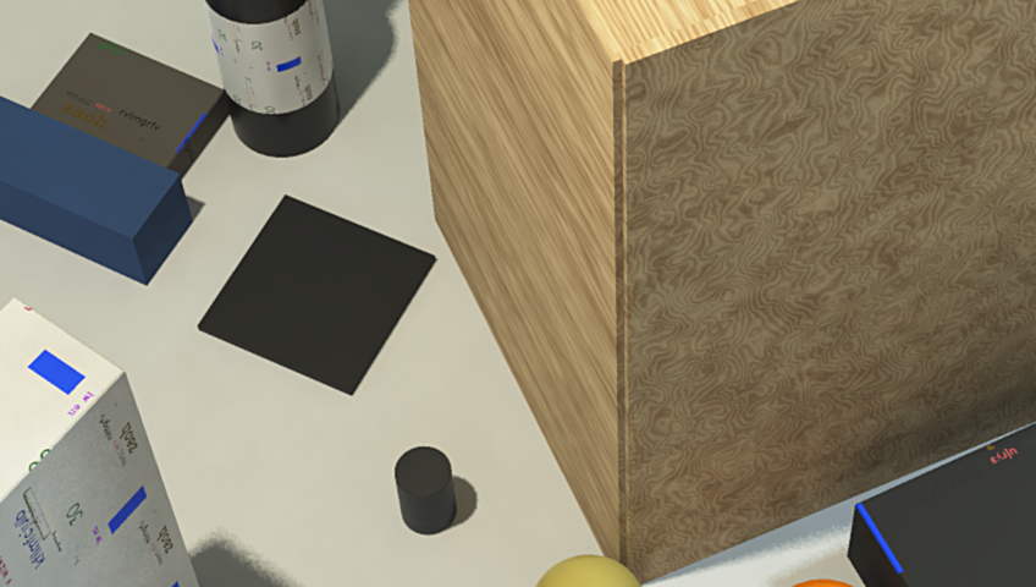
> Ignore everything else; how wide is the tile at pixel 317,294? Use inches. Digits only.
3.6
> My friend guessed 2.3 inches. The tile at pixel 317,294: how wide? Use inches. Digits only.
3.6
